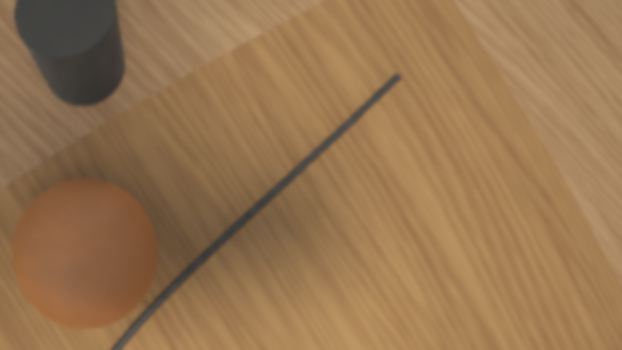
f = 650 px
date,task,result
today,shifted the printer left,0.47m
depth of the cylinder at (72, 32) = 0.247m
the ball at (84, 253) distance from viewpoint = 0.244m
